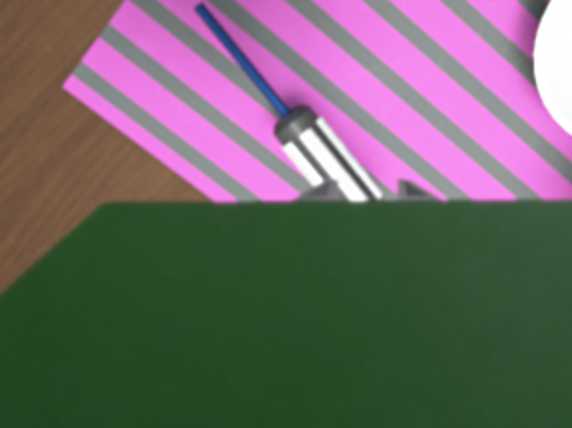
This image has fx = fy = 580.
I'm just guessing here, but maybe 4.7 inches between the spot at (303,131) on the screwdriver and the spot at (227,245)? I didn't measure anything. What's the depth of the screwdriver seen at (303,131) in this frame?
10.3 inches
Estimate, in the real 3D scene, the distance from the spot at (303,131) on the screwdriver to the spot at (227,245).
7.7 inches
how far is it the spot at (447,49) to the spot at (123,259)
8.8 inches
